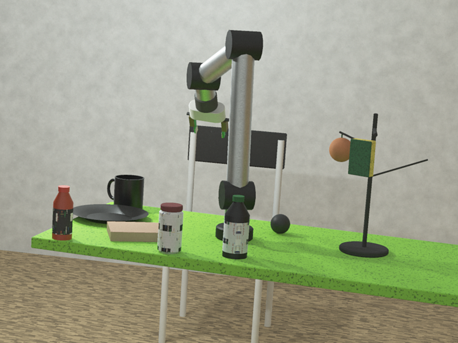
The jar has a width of 0.06 metres.
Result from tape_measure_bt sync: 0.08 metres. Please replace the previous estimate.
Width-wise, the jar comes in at 0.08 metres.
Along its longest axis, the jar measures 0.17 metres.
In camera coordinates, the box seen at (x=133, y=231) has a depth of 3.72 metres.
